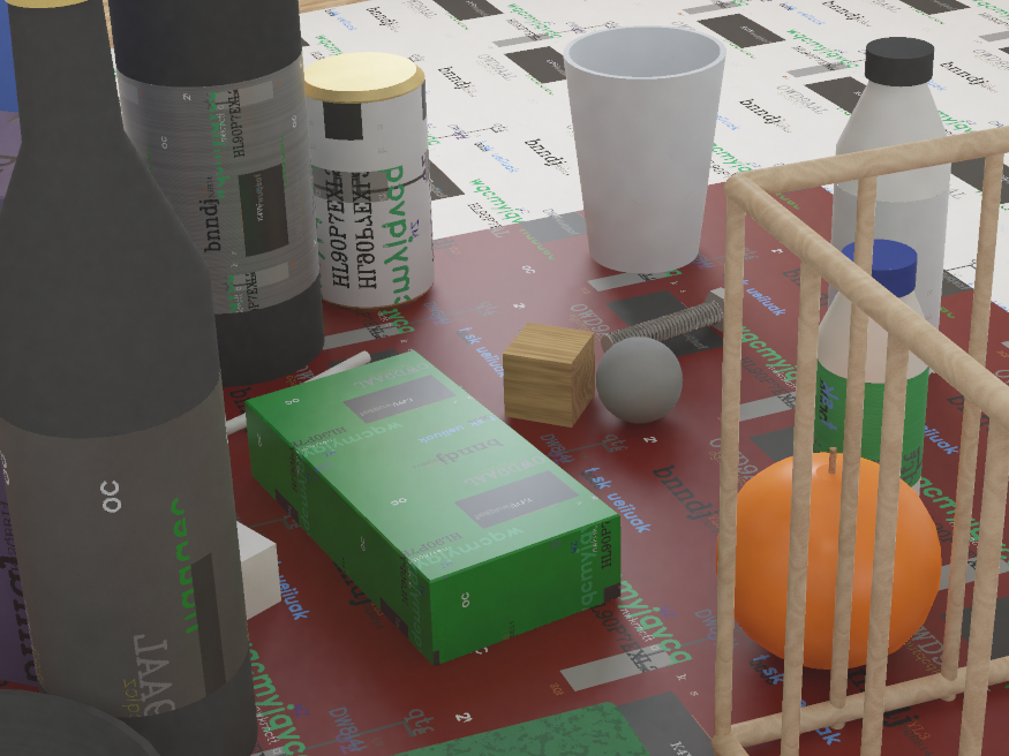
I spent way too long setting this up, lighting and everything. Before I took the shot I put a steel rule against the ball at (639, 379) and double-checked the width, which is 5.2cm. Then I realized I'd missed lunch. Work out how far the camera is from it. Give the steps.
Physical size ~ 5.2 cm, as given
Edge pixels: (596, 380), (682, 380)
Size in the image = 682 - 596 = 86 px
Focal length ~ 1990 px
Distance from the camera = focal length * physical size / size in the image = 1990 * 5.2 / 86 = 120.3 cm
